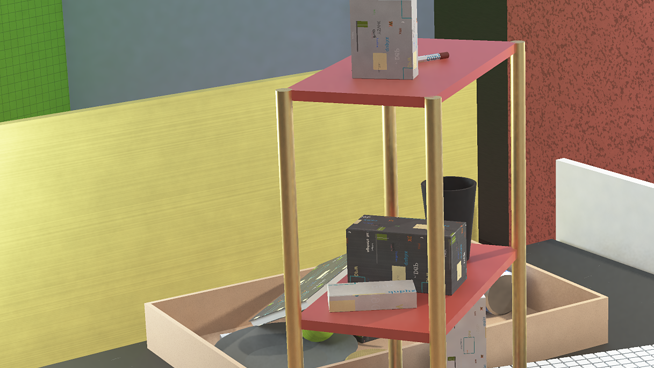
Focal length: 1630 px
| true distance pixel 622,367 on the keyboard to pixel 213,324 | 0.66m. |
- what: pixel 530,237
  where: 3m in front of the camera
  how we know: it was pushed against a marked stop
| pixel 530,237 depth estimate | 3m. |
